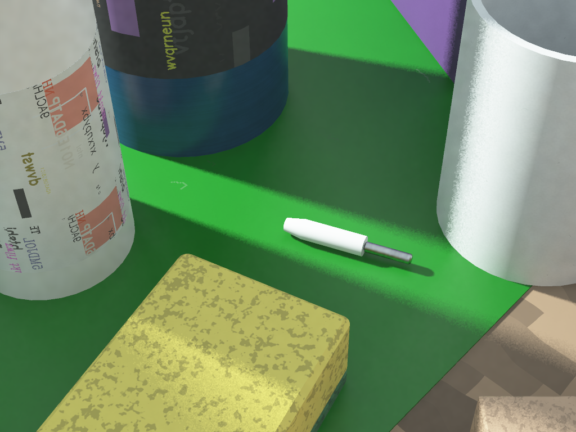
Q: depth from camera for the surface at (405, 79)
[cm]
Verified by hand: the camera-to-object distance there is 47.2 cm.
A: 47.2 cm.
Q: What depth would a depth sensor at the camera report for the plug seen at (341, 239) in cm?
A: About 38.3 cm.
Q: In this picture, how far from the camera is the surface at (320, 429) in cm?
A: About 32.8 cm.
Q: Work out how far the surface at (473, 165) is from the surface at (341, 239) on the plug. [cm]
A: About 6.5 cm.
